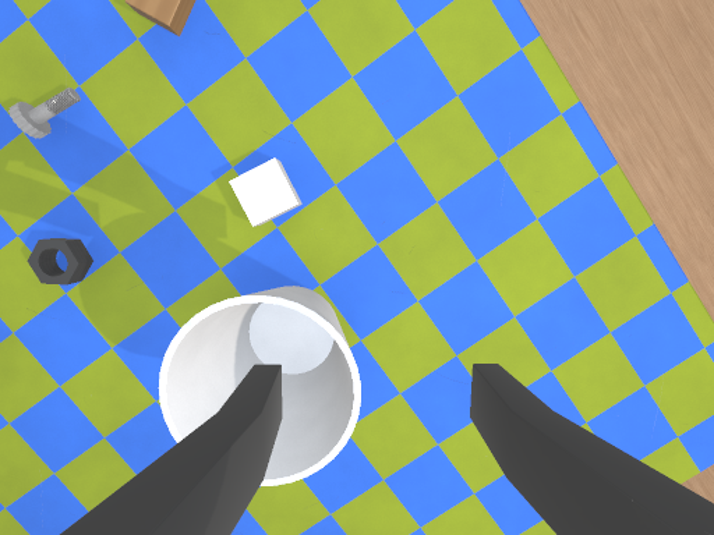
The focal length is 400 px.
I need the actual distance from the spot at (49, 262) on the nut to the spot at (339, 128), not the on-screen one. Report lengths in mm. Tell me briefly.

Looks like 190 millimetres.

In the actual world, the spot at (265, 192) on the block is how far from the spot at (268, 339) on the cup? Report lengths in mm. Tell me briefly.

90 millimetres or so.

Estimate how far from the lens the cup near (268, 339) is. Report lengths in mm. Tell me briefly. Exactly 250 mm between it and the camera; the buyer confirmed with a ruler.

250 millimetres, as you mentioned.

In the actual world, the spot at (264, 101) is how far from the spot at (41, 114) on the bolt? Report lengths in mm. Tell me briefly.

It comes to 123 millimetres.

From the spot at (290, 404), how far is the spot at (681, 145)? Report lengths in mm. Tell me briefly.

Straight line: 1130 millimetres.

